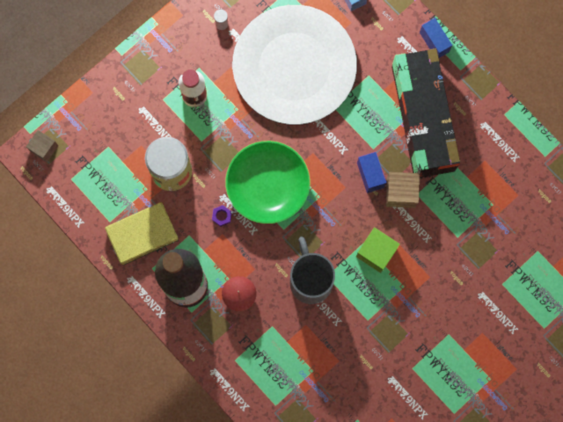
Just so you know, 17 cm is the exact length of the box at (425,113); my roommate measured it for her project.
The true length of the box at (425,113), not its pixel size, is 17 cm.
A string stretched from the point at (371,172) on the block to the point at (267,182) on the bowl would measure 15 cm.
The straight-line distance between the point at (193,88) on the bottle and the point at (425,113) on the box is 32 cm.
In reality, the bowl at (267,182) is 11 cm wide.
